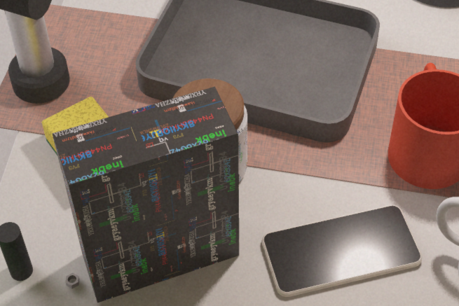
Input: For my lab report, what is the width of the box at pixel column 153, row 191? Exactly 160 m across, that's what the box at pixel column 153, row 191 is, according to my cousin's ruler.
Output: I think there's been a mix-up: it looks like 155 millimetres, not 160 m.
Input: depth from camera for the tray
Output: 1156 millimetres
